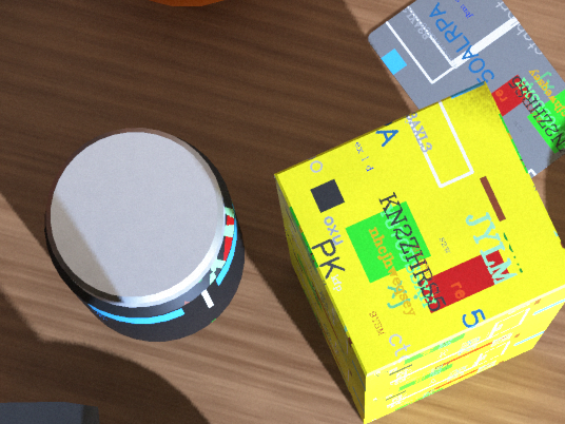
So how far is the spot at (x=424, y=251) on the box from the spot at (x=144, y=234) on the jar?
~13.7cm
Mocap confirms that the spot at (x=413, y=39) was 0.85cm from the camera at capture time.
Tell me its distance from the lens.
About 95.9cm, going by the photo. Is 0.85cm a typo?
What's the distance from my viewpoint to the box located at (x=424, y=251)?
~74cm
